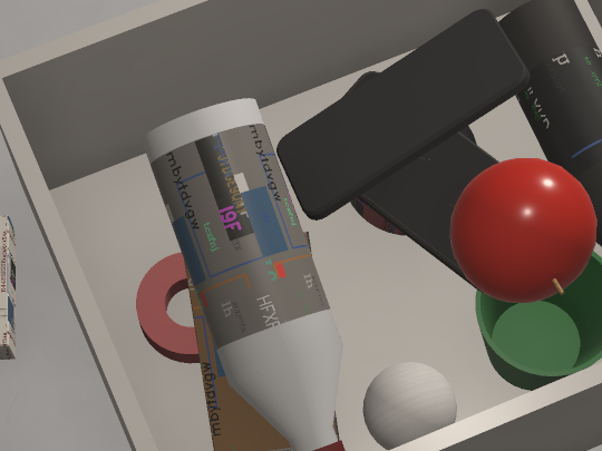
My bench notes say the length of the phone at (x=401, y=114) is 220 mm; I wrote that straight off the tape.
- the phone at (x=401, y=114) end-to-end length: 220 mm.
